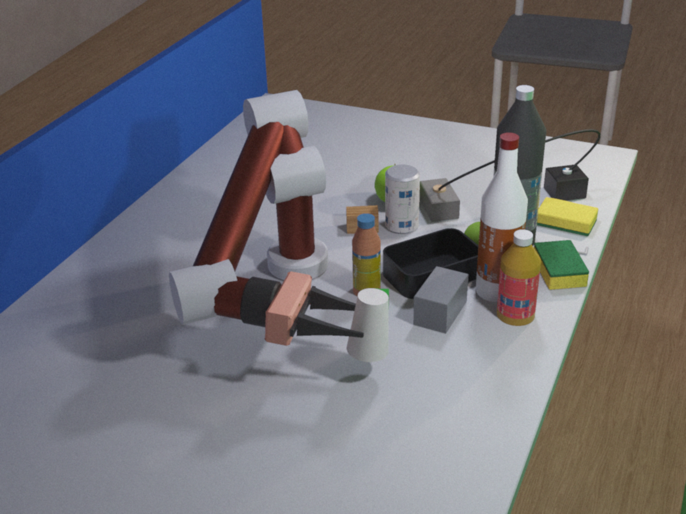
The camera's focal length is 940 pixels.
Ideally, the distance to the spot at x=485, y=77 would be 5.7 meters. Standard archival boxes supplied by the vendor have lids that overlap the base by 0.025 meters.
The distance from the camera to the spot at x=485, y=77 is 4.2 meters.
